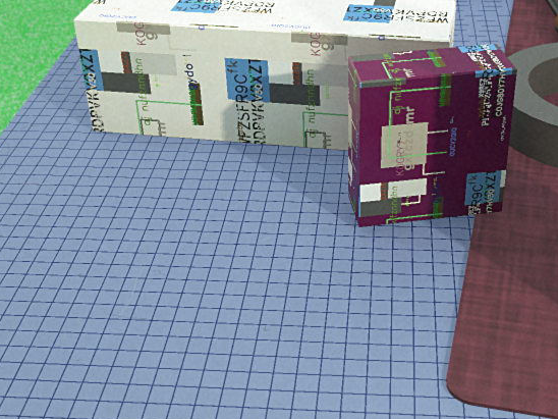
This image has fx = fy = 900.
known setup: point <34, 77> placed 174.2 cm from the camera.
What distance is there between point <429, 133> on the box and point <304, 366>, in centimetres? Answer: 9.8 cm.
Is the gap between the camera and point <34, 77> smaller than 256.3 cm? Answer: Yes.
